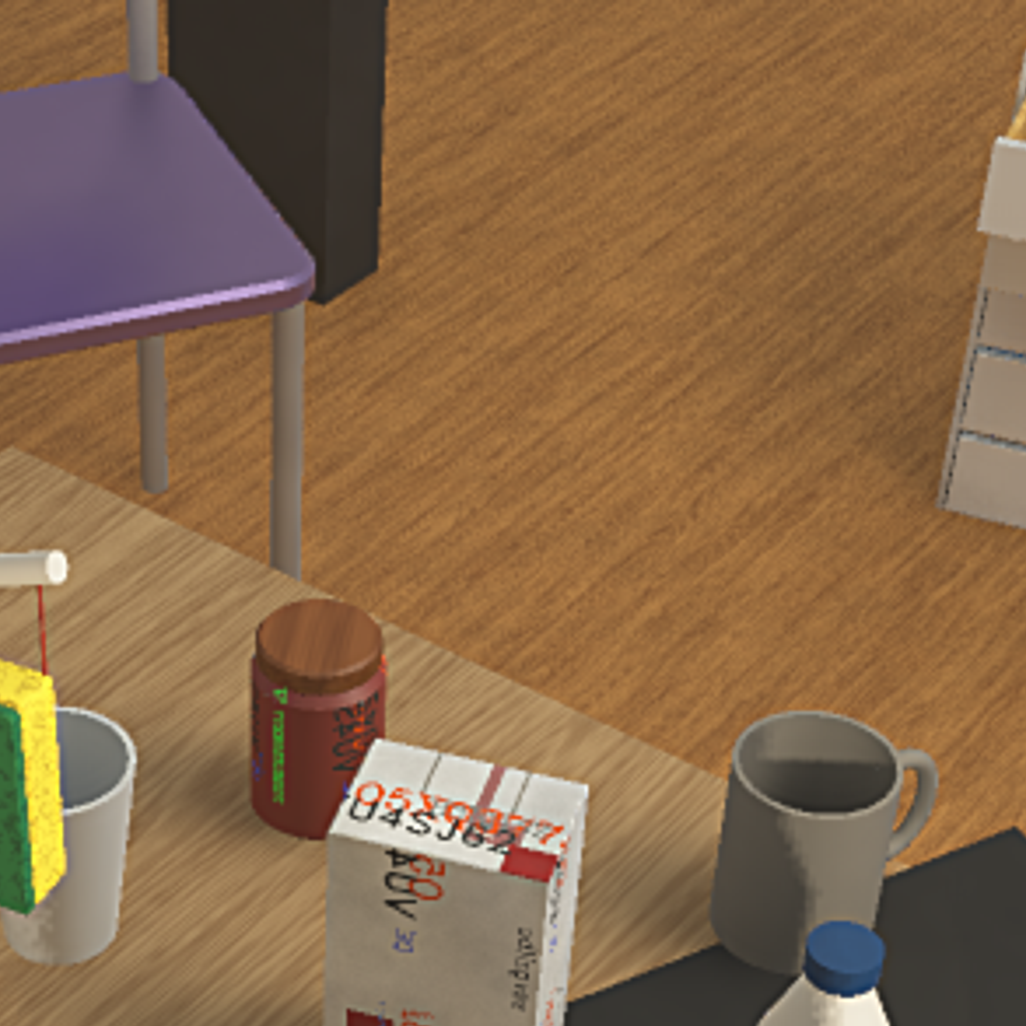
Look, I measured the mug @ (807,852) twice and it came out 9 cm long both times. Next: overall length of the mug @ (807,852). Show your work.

Real size ≈ 9.0 cm, as given
So the length is 9.0 cm.
